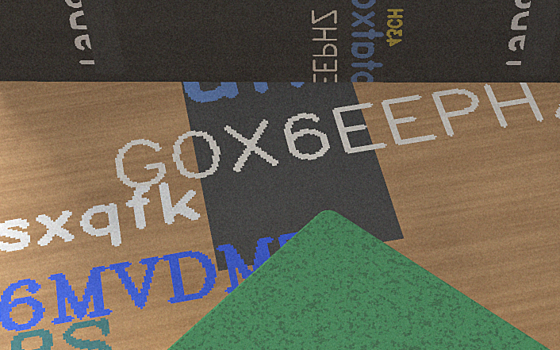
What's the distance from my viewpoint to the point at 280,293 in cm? The camera is separated from the point at 280,293 by 25.9 centimeters.
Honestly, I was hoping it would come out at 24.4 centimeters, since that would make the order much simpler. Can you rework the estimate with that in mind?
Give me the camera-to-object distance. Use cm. The distance between the lens and the point at 280,293 is 25.9 centimeters.
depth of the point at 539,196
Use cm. In camera coordinates, the point at 539,196 has a depth of 31.1 centimeters.
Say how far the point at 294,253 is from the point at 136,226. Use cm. Going straight from the point at 294,253 to the point at 136,226 covers 6 centimeters.
